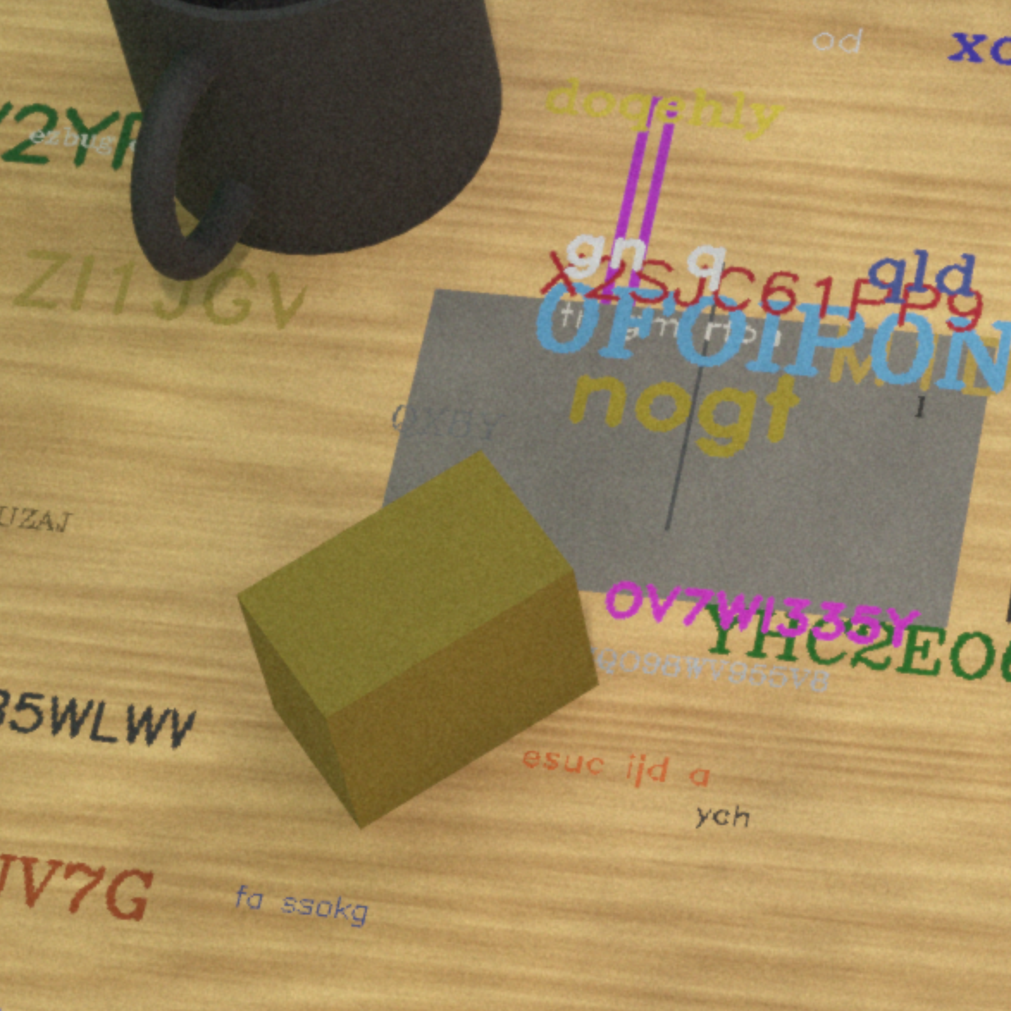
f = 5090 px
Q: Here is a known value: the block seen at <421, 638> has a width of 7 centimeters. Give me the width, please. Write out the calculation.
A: Actual size = 7.0 cm (your figure)
There's nothing to calculate: the width is 7.0 cm.
